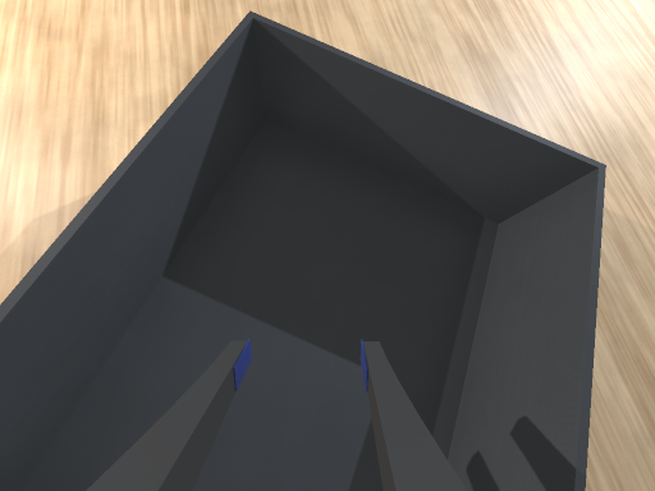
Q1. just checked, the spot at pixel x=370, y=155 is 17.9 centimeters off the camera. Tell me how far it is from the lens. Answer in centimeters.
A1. 17.9 centimeters, going by the figure you gave.

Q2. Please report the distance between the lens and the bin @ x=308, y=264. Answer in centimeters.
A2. Depth: 16.3 centimeters.

